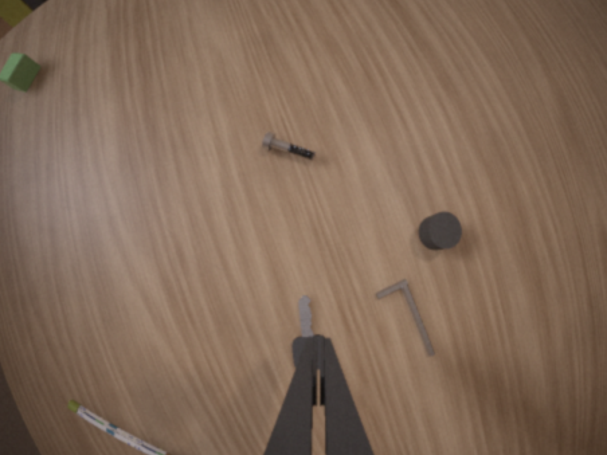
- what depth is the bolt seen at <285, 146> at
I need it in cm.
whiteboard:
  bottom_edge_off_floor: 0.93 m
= 18.2
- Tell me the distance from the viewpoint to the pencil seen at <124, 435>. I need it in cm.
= 16.1
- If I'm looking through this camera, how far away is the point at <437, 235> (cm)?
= 16.6
